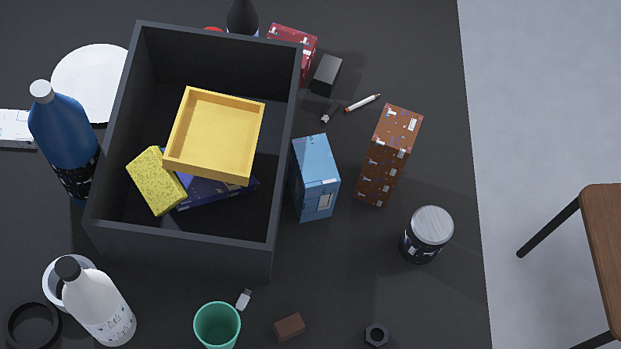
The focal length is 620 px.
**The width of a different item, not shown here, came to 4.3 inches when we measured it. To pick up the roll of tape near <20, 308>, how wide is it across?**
3.8 inches

